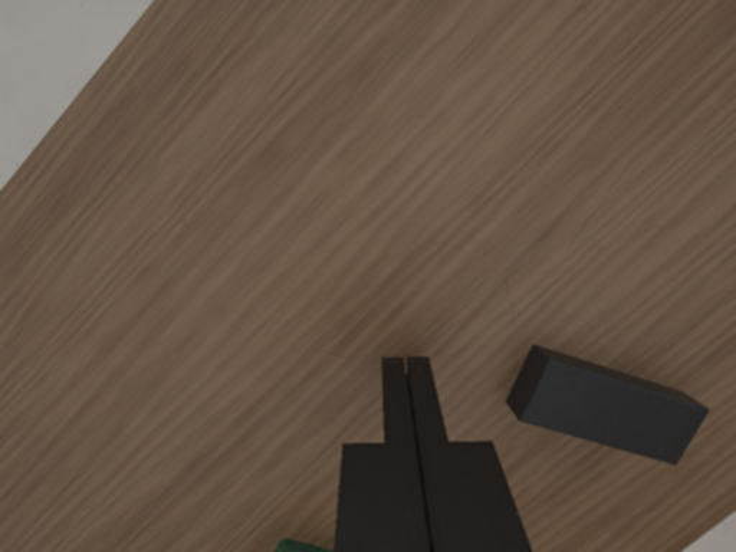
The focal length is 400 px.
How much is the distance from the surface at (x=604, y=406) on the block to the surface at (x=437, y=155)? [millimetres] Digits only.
107
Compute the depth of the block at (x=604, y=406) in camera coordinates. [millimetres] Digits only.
144
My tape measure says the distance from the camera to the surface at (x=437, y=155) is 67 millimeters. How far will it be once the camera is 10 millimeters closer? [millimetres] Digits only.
57
